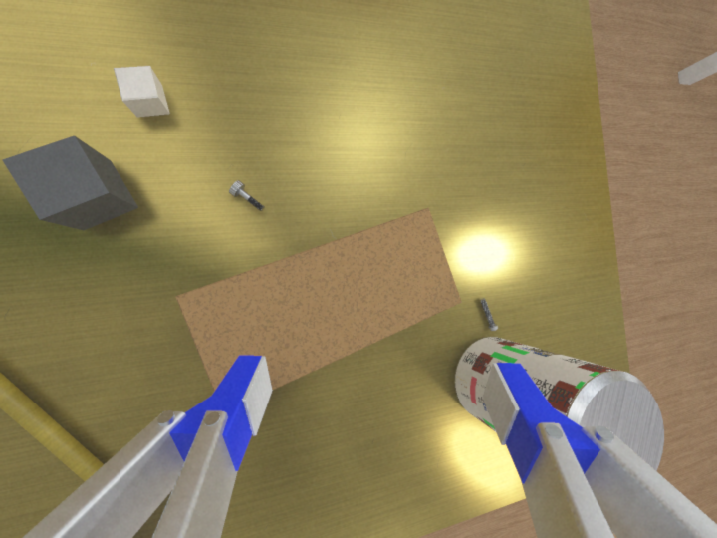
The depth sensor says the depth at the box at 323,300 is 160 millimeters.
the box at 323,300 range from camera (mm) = 160
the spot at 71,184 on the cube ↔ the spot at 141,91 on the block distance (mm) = 64
